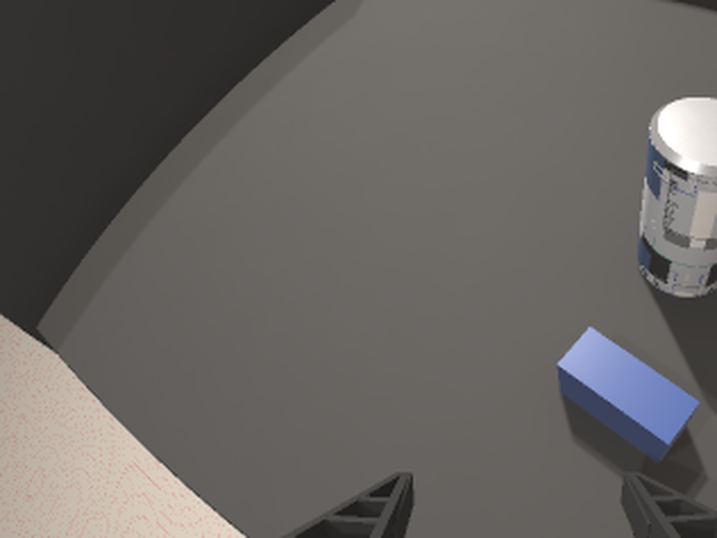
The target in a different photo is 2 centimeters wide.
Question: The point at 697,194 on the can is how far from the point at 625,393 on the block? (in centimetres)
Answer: Roughly 11.3 centimeters.

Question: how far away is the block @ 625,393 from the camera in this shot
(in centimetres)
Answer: I'd estimate 25.2 centimeters.

